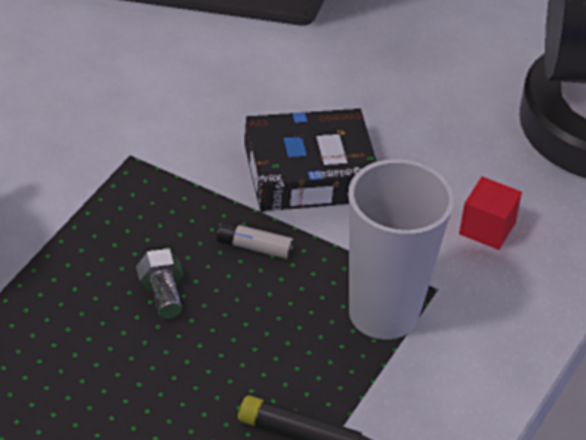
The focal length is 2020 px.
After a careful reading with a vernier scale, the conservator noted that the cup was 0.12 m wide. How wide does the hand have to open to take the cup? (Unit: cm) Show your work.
True span = 12.0 cm, as given
There's nothing to calculate: the width is 12.0 cm.
